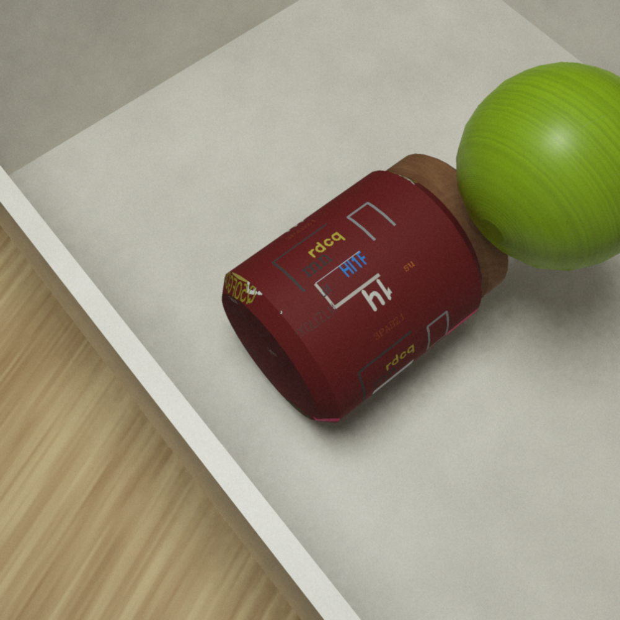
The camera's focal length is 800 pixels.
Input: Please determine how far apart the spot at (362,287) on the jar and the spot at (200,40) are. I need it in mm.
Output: 203
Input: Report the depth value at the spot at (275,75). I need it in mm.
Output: 428
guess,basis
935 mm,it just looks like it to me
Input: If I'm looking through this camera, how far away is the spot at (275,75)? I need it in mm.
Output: 428
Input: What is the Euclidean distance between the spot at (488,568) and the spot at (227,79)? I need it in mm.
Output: 276
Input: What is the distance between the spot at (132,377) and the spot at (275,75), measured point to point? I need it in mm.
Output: 235
